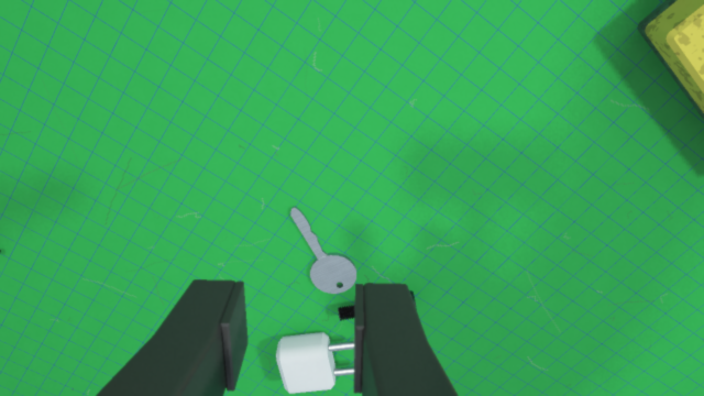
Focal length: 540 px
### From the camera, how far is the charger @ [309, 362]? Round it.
I'd say 30 cm.

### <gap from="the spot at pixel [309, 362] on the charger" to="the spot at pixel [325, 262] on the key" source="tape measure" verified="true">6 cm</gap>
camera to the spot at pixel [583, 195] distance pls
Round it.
The depth is 28 cm.

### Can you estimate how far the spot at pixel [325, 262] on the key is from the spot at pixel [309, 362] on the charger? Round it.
Straight line: 6 cm.

